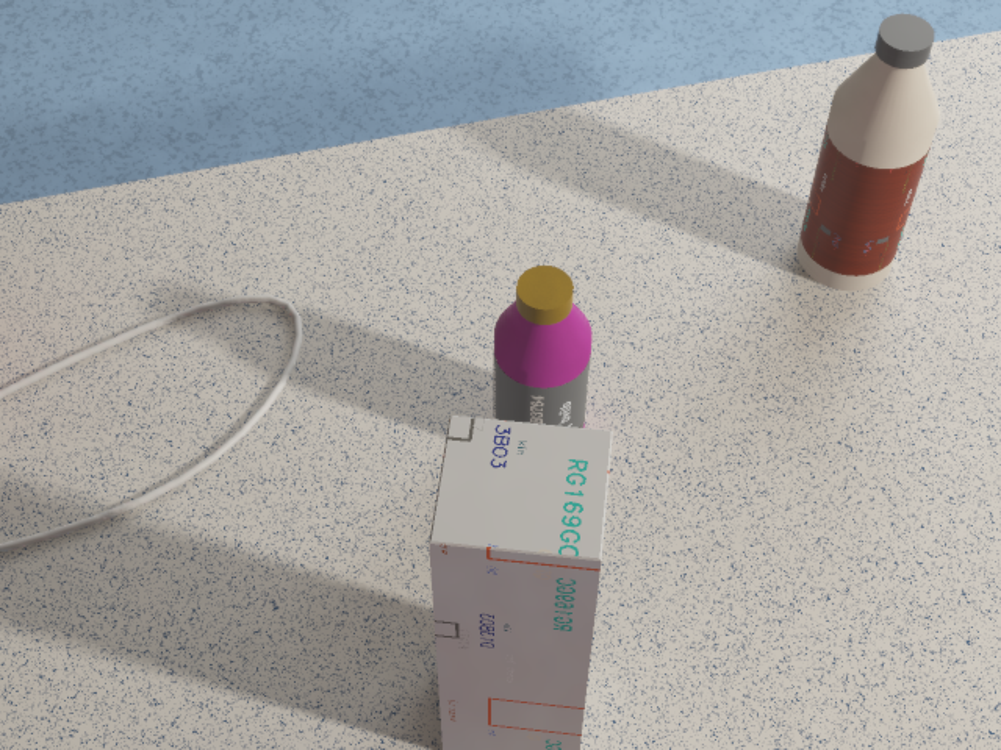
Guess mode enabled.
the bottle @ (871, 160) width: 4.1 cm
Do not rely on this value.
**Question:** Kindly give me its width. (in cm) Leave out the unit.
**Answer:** 6

